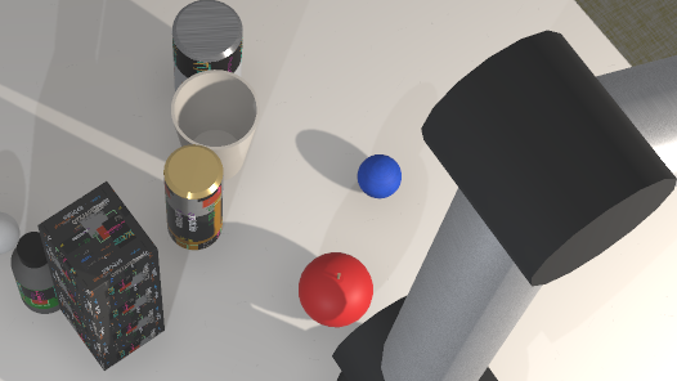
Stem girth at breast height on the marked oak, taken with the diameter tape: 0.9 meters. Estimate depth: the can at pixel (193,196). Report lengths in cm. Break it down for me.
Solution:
Real size: about 5.0 cm
Endpoints: (165, 196), (222, 196)
Size in pixels = 222 - 165 = 57 px
Focal length: about 1570 px
Distance = focal length * real size / size in pixels = 1570 * 5.0 / 57 = 137.7 cm
